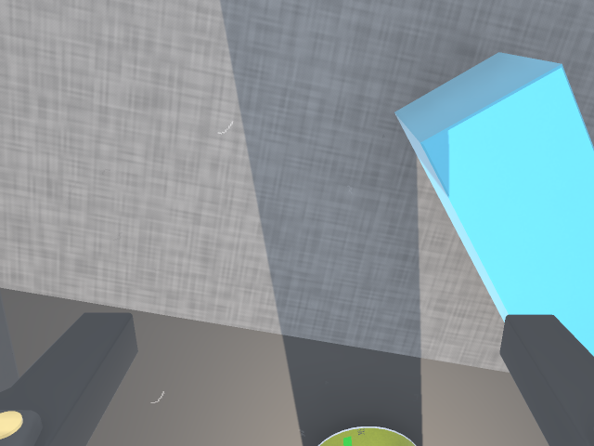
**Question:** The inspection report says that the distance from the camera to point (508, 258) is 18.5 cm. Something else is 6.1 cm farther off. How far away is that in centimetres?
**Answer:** 24.6 cm

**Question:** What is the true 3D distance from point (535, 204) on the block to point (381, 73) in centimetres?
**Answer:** 8.9 cm

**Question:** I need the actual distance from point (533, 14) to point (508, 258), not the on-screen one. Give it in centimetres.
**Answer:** 10.8 cm

